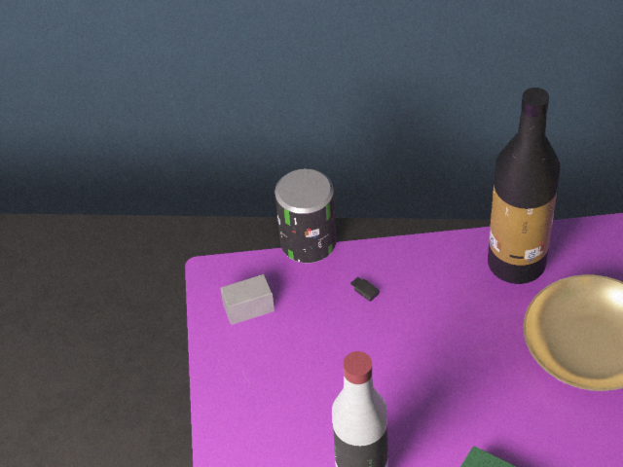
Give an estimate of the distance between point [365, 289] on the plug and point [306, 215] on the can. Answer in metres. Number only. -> 0.13
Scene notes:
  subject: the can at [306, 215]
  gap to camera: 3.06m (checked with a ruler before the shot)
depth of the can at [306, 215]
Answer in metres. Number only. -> 3.06
